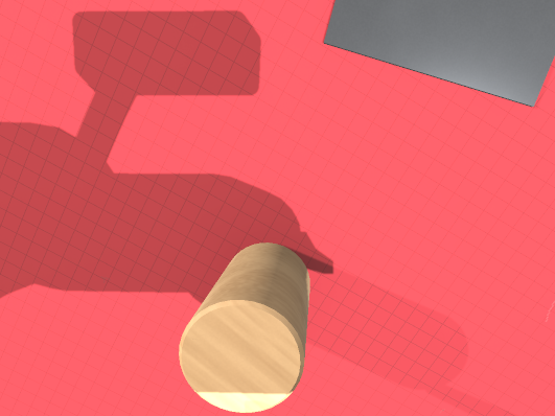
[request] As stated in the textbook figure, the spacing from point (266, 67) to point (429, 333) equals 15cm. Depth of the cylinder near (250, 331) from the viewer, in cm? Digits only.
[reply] 12.8
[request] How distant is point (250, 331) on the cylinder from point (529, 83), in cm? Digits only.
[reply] 15.4
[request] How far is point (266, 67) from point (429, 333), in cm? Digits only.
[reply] 15
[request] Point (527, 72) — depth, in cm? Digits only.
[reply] 16.4
